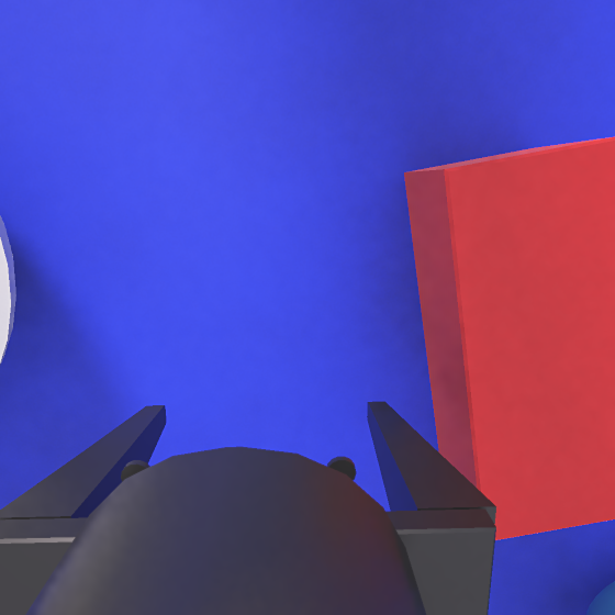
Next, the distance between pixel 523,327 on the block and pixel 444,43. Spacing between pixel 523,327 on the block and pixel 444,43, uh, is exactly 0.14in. That 0.14in doesn't fit this picture. I'd estimate 3.4in.
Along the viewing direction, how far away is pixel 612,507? ~5.3in
